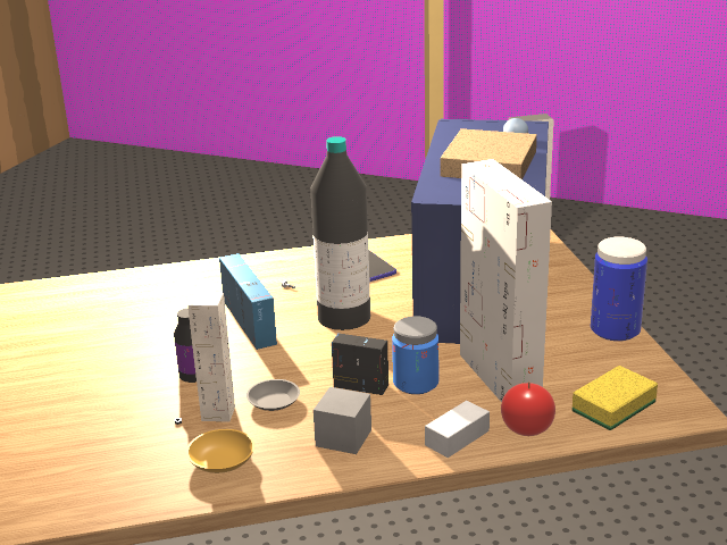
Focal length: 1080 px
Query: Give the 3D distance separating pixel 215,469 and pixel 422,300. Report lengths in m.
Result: 0.5 meters
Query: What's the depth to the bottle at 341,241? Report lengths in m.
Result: 1.7 meters
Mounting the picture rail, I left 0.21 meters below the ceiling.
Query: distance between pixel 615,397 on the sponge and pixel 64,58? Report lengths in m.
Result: 4 meters
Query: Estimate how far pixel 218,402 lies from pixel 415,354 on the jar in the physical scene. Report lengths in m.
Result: 0.3 meters
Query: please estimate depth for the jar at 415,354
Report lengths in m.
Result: 1.5 meters
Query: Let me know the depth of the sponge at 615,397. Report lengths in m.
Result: 1.5 meters
